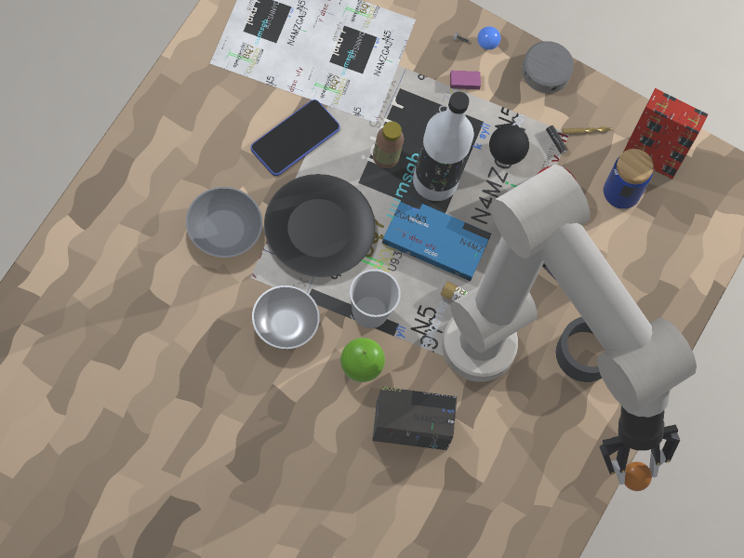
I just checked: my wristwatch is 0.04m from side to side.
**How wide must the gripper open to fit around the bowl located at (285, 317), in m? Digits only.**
0.1

